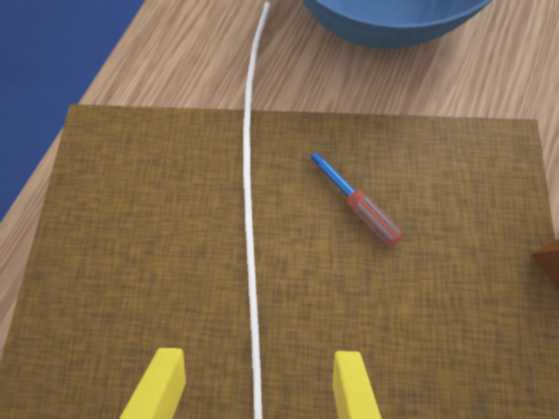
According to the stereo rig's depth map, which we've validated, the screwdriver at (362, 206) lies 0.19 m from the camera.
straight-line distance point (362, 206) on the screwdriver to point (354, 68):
0.109 m
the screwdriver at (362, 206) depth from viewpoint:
0.19 m
